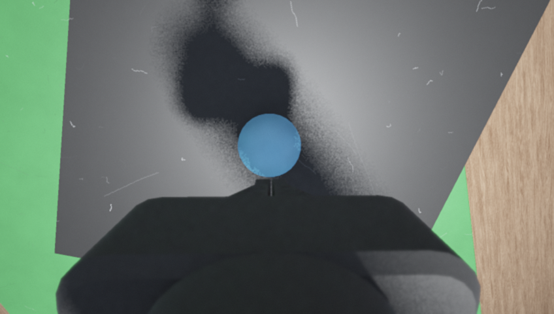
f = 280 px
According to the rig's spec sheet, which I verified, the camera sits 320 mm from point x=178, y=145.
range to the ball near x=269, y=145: 259 mm.
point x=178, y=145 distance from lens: 320 mm.
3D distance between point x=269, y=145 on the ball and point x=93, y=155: 213 mm.
